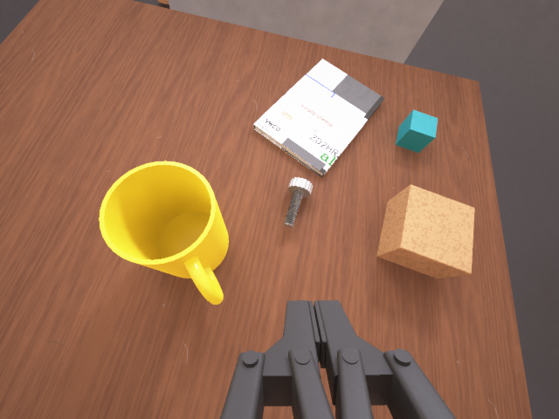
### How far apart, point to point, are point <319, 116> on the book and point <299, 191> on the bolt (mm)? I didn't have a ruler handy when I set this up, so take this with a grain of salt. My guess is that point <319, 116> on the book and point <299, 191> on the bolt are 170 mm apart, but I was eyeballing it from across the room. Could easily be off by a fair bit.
Looks like 127mm.

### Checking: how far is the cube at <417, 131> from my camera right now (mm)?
Approximately 321mm.

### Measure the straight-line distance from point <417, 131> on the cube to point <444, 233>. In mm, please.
About 144mm.

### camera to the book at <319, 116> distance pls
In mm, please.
The depth is 344mm.

